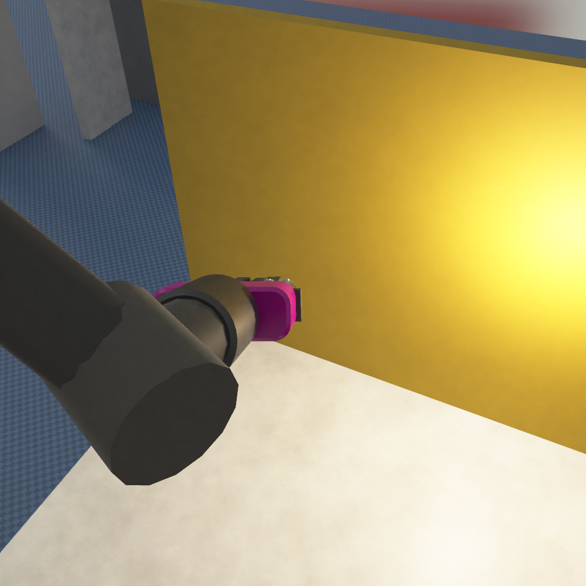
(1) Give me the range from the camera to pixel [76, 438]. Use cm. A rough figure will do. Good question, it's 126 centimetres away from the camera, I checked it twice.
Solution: 126 centimetres
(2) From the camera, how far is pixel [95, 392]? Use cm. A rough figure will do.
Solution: about 16 centimetres
